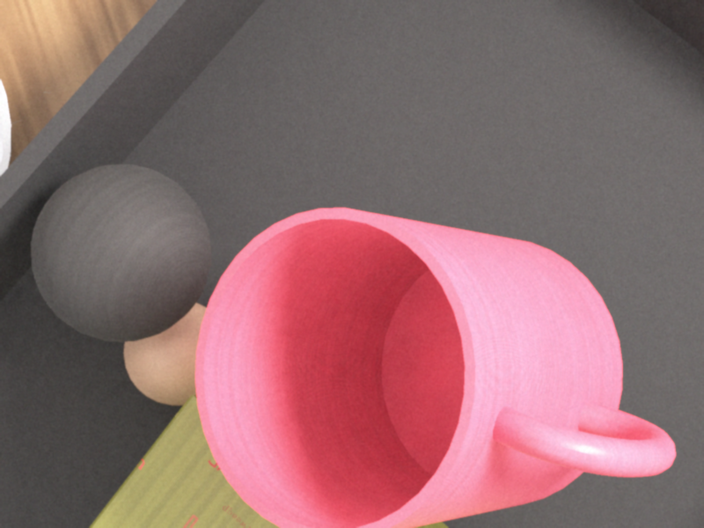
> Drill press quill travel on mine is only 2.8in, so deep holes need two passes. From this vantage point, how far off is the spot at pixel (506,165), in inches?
21.4
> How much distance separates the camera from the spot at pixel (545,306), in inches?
15.6
